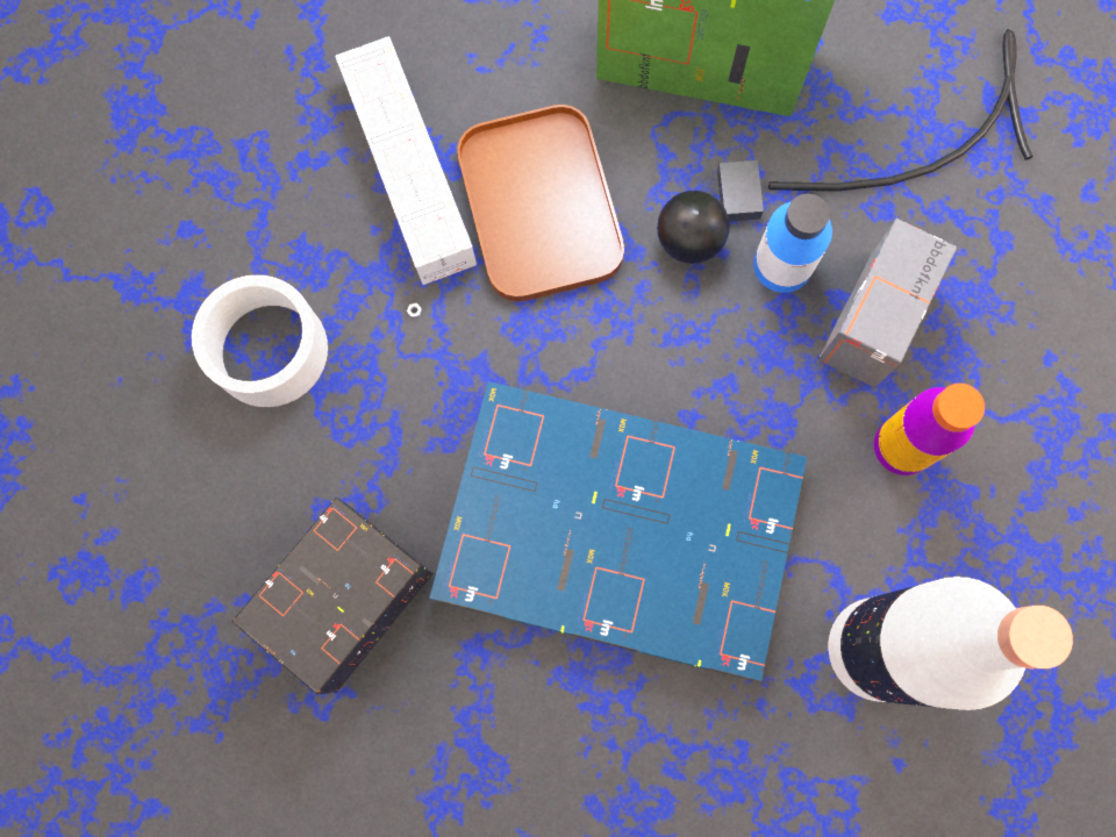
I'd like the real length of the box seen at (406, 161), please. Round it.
20 cm
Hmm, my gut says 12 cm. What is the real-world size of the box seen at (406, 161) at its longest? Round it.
20 cm
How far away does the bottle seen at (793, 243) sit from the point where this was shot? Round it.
82 cm
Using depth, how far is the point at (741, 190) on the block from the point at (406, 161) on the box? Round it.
27 cm
